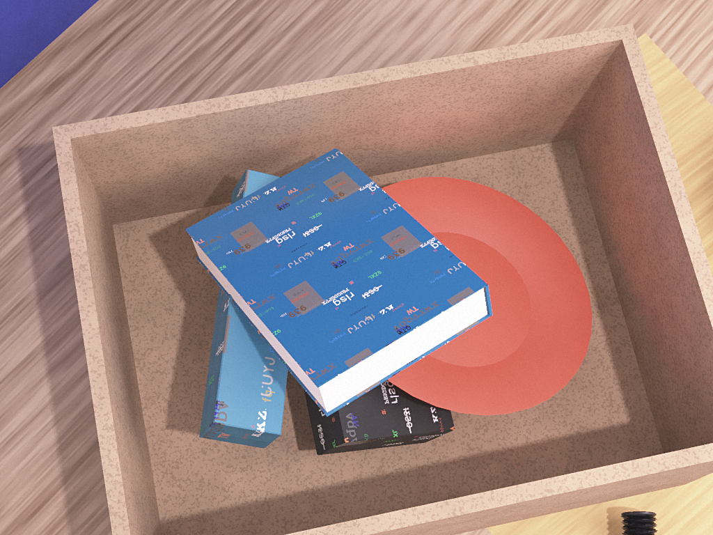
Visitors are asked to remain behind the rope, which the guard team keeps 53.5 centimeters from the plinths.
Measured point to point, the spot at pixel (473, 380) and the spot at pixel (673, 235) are 17.1 centimeters apart.
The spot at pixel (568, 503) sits 80.8 centimeters from the camera.
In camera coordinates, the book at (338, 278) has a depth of 73.7 centimeters.
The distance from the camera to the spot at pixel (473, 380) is 83.3 centimeters.
